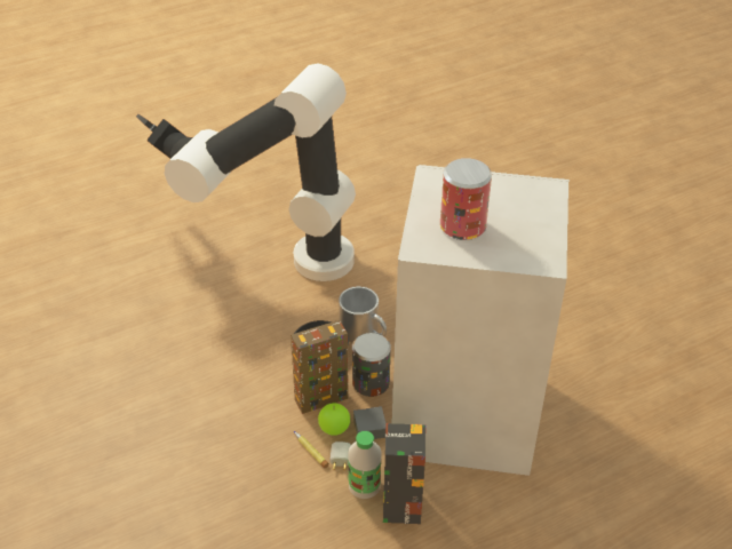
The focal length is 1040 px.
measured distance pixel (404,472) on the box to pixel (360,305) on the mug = 0.53 m
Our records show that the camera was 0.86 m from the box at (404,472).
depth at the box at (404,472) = 0.86 m
